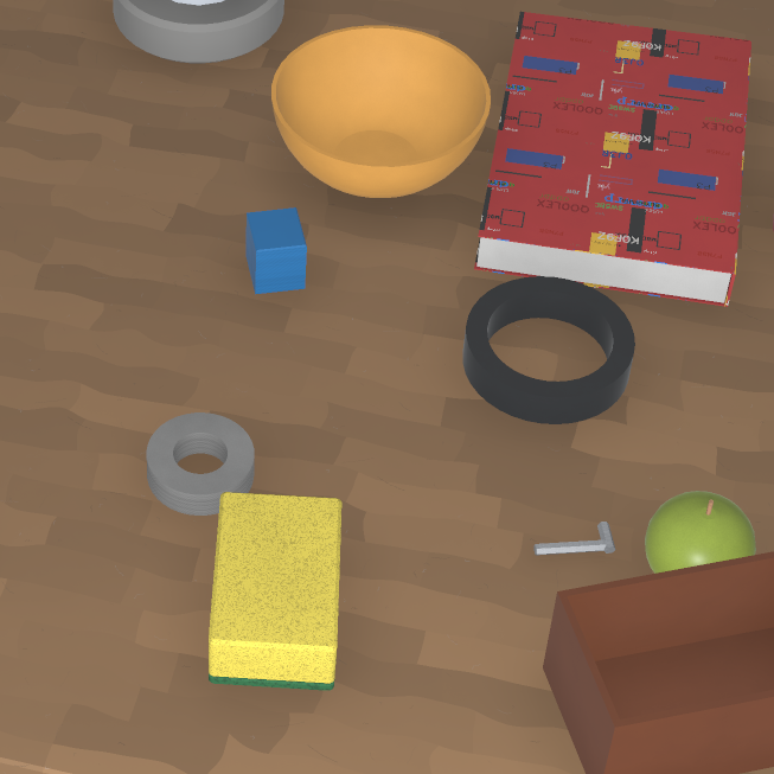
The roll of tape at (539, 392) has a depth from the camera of 129 centimetres.
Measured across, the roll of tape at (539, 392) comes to 10 centimetres.
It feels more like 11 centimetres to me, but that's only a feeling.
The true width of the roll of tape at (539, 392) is 10 centimetres.
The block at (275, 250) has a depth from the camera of 136 centimetres.
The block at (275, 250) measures 4 centimetres across.
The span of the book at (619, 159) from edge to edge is 16 centimetres.
